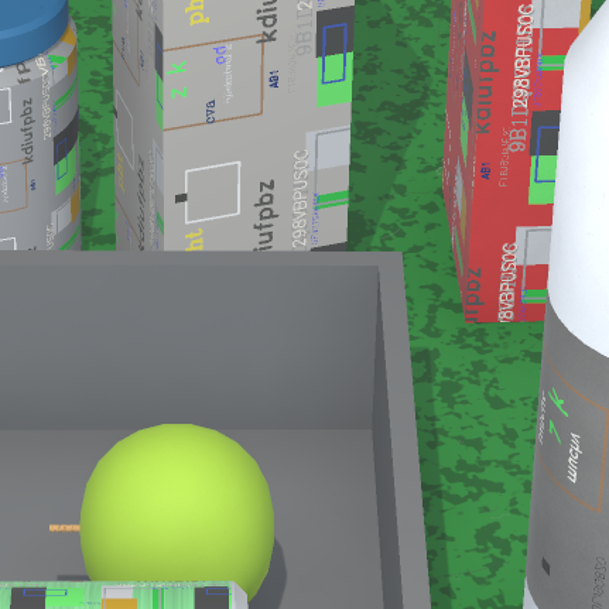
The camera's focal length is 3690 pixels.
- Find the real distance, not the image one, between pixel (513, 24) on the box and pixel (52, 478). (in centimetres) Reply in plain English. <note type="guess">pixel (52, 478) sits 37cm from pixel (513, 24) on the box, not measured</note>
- As the crow flies, pixel (513, 24) on the box to pixel (52, 478) is 22.6 centimetres.
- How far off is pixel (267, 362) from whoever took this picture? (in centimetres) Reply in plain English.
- The range from the camera to pixel (267, 362) is 129.7 centimetres.
